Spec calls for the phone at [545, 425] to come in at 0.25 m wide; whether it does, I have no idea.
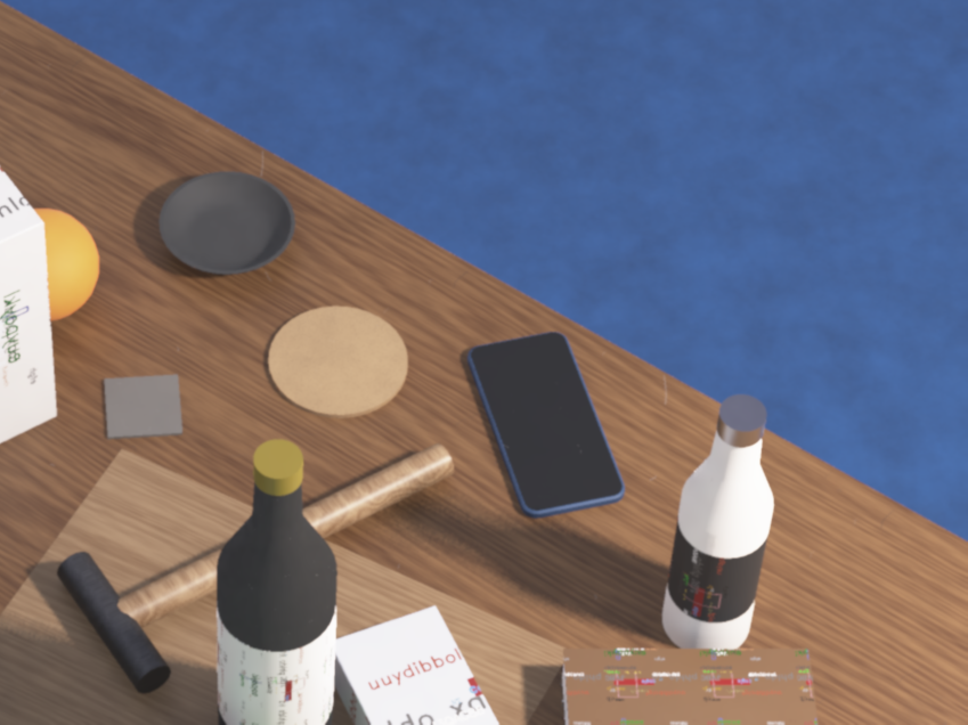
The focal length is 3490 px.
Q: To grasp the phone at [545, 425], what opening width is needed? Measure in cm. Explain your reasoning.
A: Distance from the camera ≈ 249.2 cm
Edges: (497, 442), (593, 407)
Apparent size = √((593 − 497)² + (442 − 407)²) = 102 px
Real size = distance from the camera × apparent size / focal length = 249.2 × 102 / 3490 = 7.3 cm
